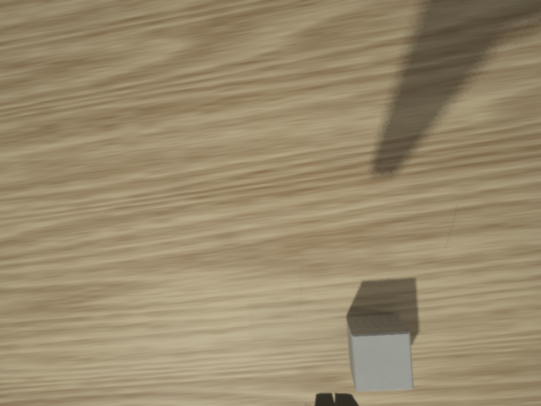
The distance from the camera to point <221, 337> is 225 millimetres.
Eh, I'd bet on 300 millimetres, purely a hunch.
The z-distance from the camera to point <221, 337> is 225 millimetres.
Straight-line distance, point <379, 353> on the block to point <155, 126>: 172 millimetres.
